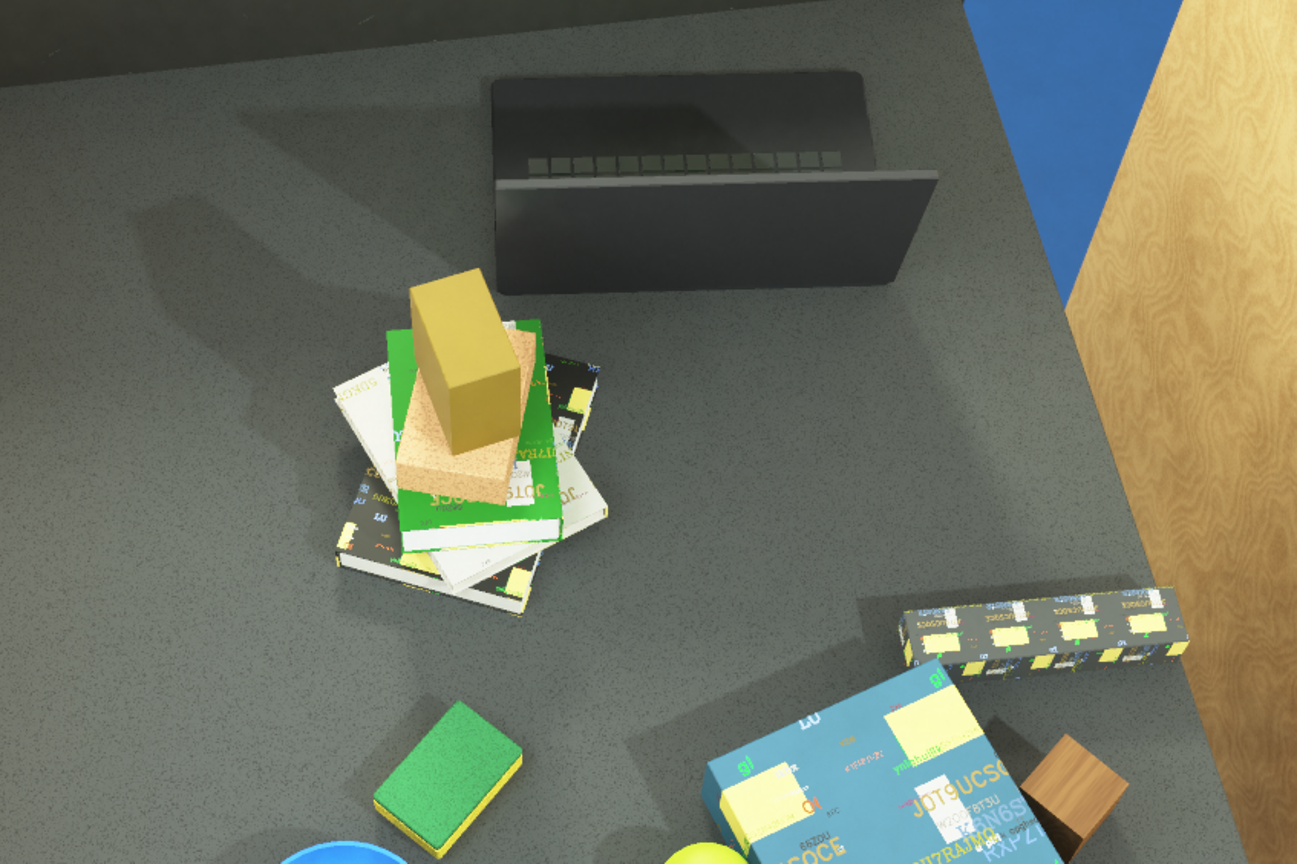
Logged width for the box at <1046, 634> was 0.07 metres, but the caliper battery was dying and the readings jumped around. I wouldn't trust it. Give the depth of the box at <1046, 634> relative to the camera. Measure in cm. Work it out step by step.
True size ~ 5.4 cm
Edges: (1039, 599), (1046, 674)
Apparent size = sqrt((1046 - 1039)**2 + (674 - 599)**2) = 75 px
Focal length ~ 2150 px
Depth = focal length * true size / apparent size = 2150 * 5.4 / 75 = 154.8 cm
